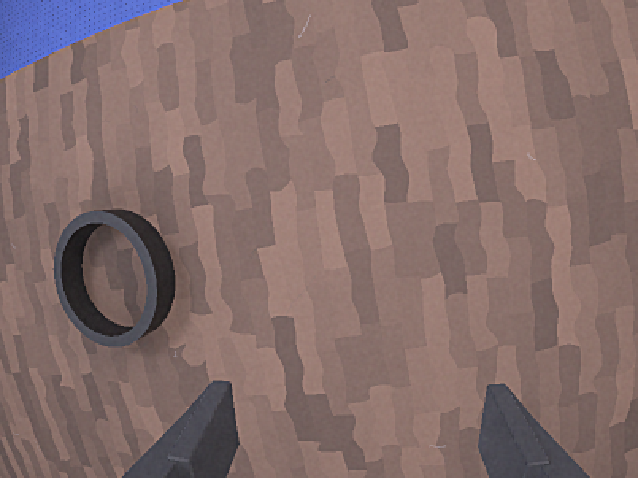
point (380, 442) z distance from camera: 276mm
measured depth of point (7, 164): 316mm
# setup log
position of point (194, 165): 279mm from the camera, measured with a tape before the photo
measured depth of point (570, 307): 242mm
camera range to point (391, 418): 272mm
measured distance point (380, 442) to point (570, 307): 150mm
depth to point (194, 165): 279mm
